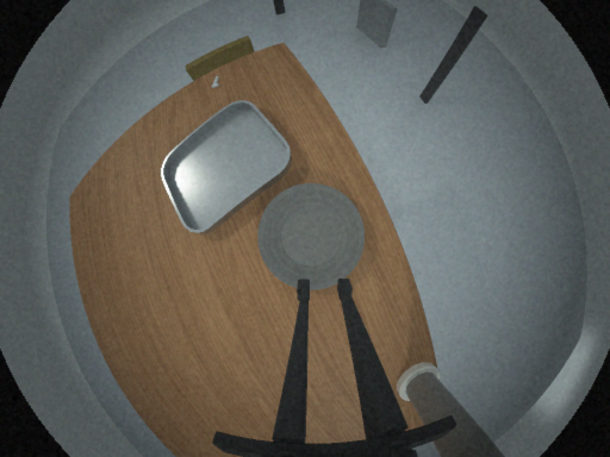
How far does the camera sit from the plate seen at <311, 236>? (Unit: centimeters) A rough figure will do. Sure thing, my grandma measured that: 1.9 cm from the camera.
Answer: About 32 cm, going by the photo. Is 1.9 cm a typo?
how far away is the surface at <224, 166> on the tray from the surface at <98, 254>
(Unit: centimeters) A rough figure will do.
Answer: That's roughly 46 cm.
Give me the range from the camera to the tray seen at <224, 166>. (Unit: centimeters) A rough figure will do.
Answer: 34 cm.
